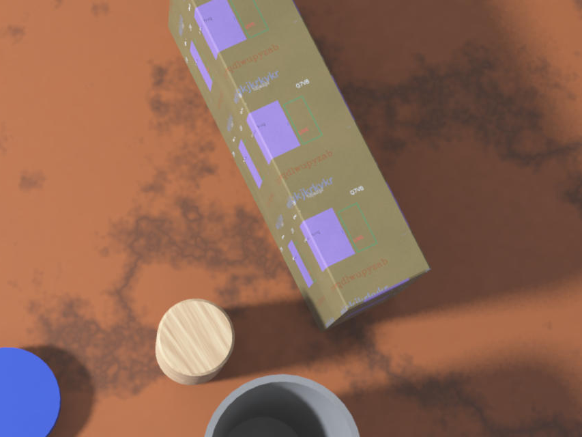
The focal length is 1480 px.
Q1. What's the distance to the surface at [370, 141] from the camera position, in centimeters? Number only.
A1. 73.9

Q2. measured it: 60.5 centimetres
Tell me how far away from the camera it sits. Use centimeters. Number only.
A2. 60.5

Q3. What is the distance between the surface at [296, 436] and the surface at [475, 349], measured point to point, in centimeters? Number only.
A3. 8.1

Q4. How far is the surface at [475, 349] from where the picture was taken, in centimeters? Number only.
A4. 59.4

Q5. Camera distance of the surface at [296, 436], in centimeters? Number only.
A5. 57.7

